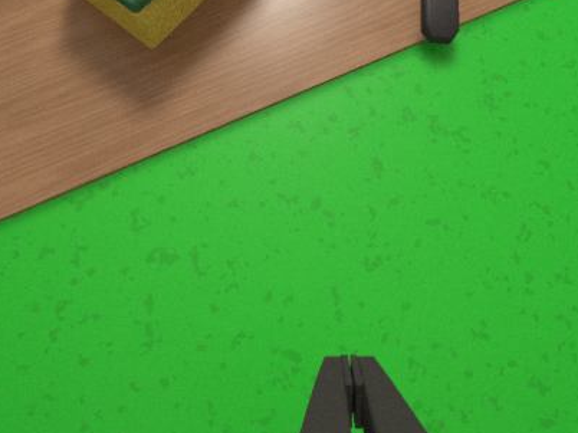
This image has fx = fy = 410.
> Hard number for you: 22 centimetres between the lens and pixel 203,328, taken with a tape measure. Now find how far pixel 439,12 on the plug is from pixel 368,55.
Straight line: 5.1 centimetres.
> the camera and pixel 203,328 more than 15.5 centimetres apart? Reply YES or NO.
YES
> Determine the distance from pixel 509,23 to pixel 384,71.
9.5 centimetres
